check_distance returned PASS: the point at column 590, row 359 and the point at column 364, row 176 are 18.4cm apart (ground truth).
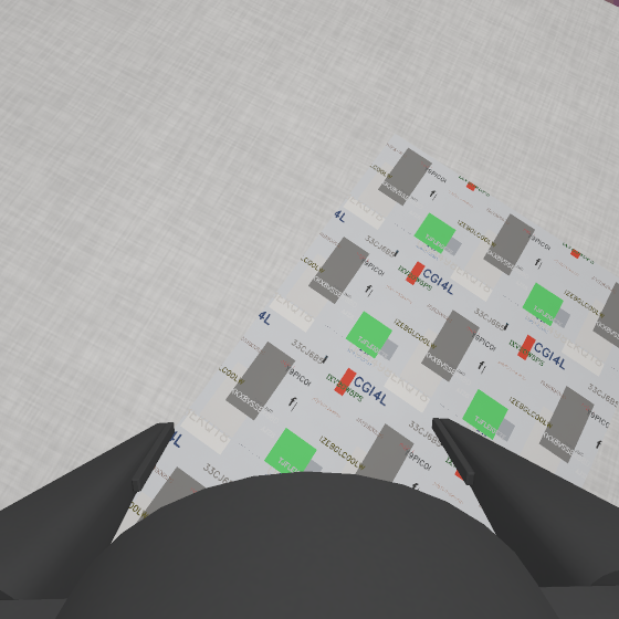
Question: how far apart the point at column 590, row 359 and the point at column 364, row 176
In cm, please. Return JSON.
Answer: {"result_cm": 18.4}

